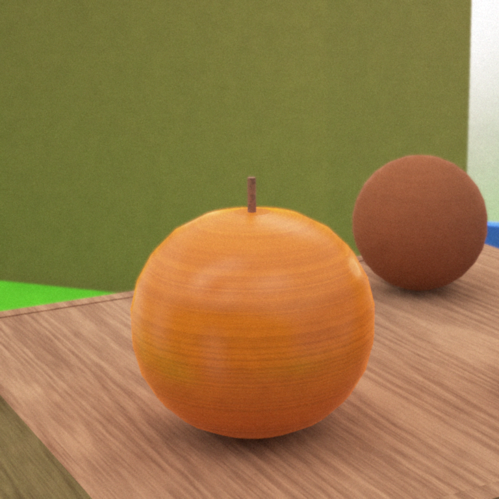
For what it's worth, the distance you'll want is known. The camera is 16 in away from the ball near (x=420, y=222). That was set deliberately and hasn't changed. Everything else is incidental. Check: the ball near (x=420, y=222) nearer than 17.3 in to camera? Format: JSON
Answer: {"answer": true}
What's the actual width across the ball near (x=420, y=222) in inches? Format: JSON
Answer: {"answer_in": 1.9}
